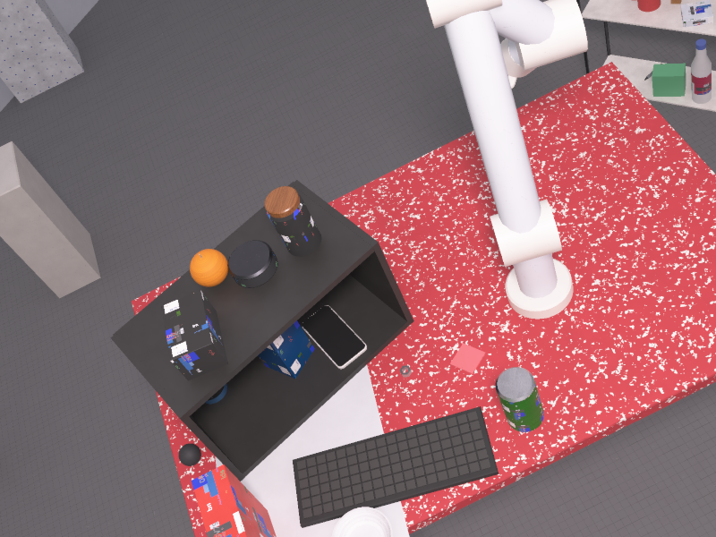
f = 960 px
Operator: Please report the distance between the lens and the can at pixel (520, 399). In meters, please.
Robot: 1.58 meters
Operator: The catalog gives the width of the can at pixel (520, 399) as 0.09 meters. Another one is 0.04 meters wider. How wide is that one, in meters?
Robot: 0.13 meters
